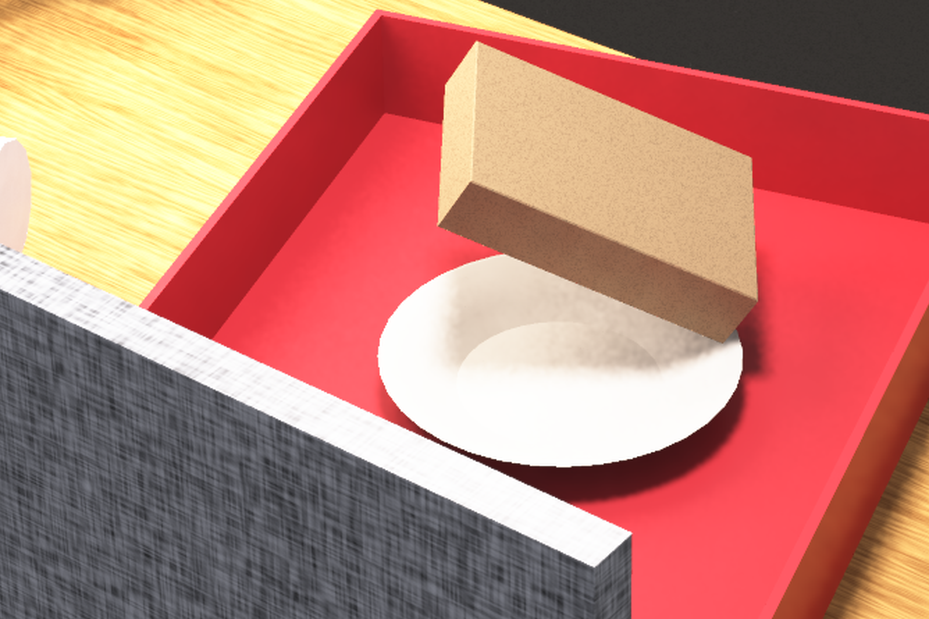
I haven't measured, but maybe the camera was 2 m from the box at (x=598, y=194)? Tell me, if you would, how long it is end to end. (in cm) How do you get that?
Depth ≈ 197.0 cm
Endpoints: (443, 128), (755, 256)
Apparent size = sqrt((755 - 443)^2 + (256 - 128)^2) = 337 px
Focal length ≈ 3540 px
Real size = depth * apparent size / focal length = 197.0 * 337 / 3540 = 18.8 cm
